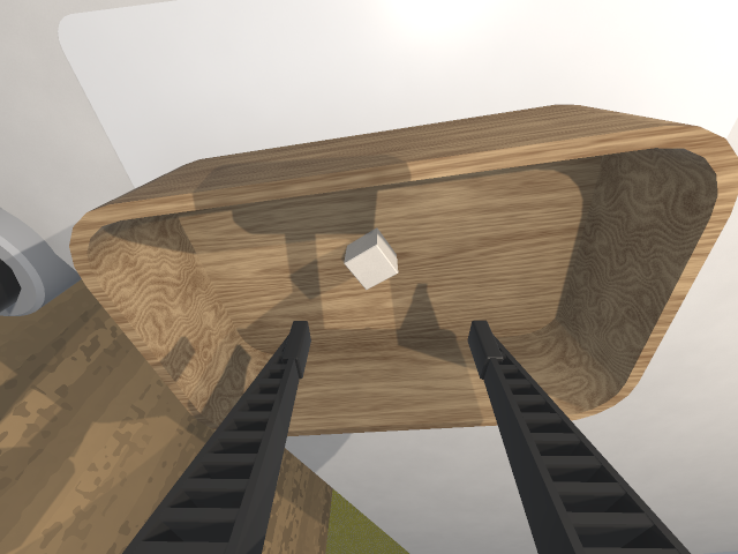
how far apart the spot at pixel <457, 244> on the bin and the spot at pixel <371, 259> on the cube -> 6 centimeters.
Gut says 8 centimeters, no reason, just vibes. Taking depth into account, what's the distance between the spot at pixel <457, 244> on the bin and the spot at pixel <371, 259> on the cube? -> 6 centimeters.
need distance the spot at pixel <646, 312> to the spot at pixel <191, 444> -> 69 centimeters.
